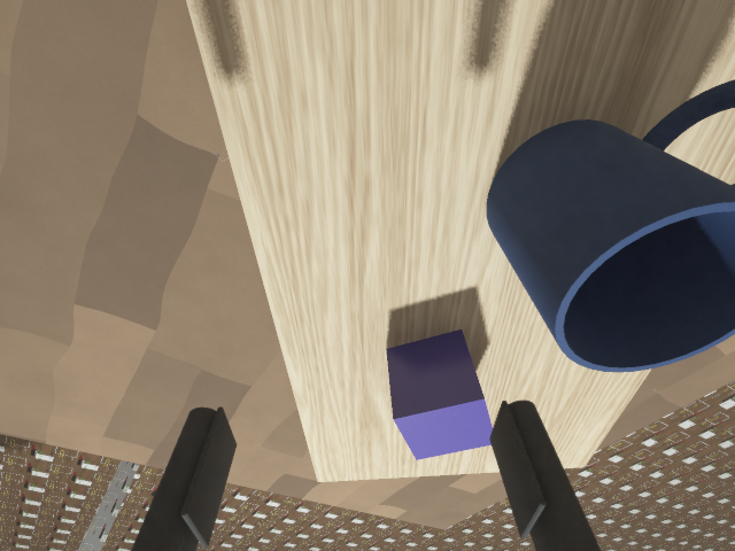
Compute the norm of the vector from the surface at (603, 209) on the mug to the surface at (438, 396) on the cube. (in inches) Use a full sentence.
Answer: In the real scene, the surface at (603, 209) on the mug and the surface at (438, 396) on the cube are separated by 6 inches, point to point.
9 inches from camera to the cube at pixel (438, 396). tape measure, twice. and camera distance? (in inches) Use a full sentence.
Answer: The range from the camera to the cube at pixel (438, 396) is 9 inches.
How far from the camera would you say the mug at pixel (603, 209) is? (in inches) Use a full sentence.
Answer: The camera is separated from the mug at pixel (603, 209) by 5 inches.
